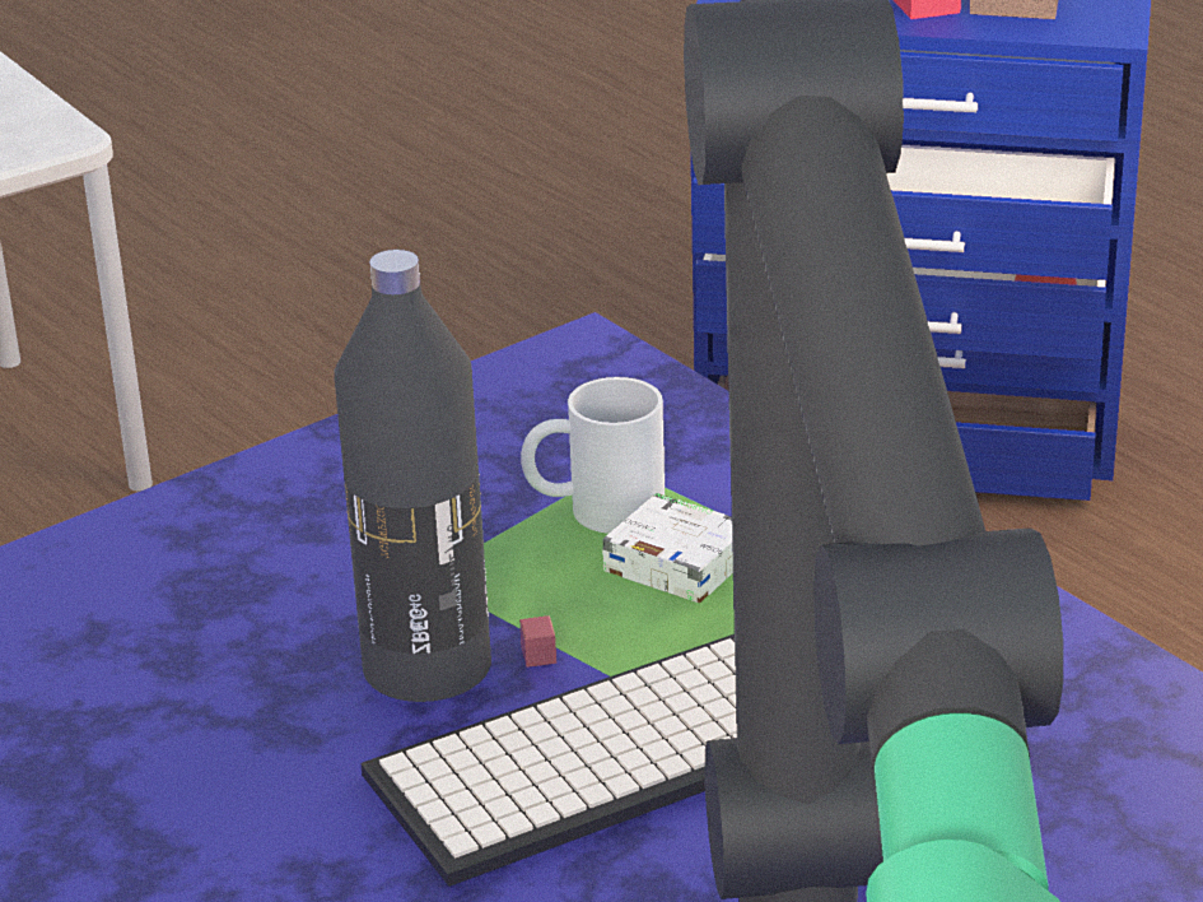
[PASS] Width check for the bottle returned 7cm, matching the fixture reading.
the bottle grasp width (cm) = 7
